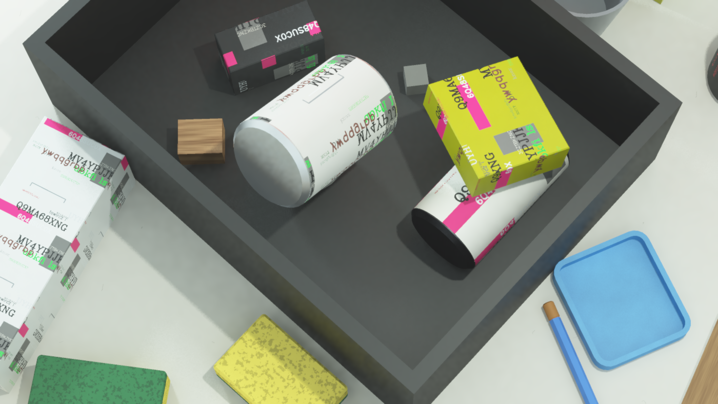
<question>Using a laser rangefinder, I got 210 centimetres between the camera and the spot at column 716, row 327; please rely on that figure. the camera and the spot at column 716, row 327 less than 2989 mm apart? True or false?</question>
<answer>True</answer>
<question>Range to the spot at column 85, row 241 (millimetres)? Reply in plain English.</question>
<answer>The spot at column 85, row 241 is at a depth of 1209 mm.</answer>
